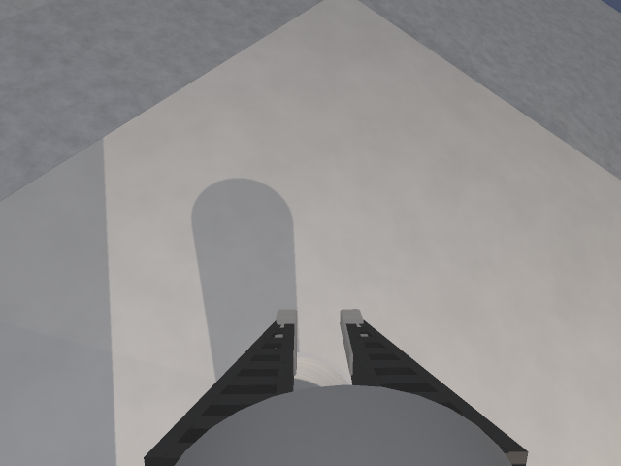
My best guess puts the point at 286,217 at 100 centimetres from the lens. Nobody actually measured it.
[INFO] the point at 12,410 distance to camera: 27.8 centimetres
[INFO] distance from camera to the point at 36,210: 35.1 centimetres
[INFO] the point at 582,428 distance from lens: 40.2 centimetres
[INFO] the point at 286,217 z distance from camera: 42.3 centimetres
